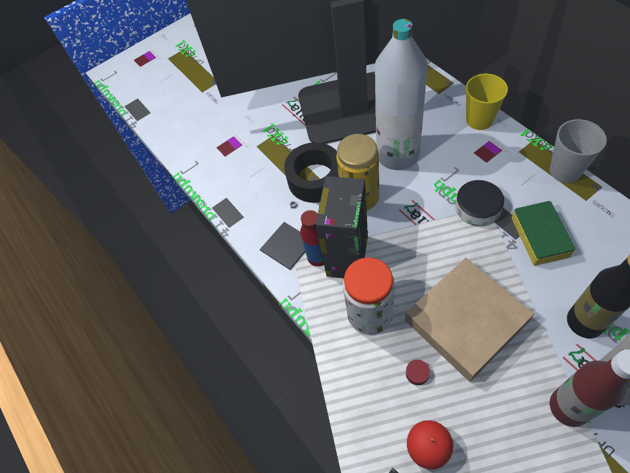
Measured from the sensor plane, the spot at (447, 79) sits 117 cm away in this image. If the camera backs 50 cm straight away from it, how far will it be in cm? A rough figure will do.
167
